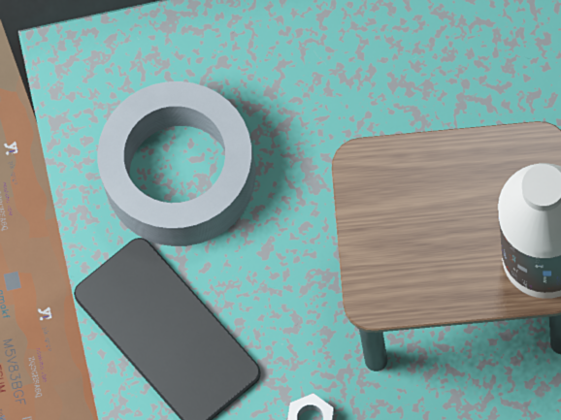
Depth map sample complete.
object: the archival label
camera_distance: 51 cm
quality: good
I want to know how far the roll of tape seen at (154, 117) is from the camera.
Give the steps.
Real size ≈ 11.3 cm
Opposite edges: (102, 180), (251, 147)
Size in the image = √((251 − 102)² + (180 − 147)²) = 153 px
Focal length ≈ 5120 px
Depth = focal length × real size ÷ size in the image = 5120 × 11.3 ÷ 153 = 378.1 cm
